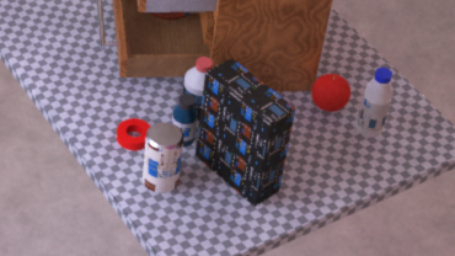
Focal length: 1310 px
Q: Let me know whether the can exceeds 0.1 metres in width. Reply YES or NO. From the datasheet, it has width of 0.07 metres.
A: NO
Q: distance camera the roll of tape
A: Depth: 2.58 metres.
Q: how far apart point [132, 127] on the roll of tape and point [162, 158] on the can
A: Straight line: 0.19 metres.
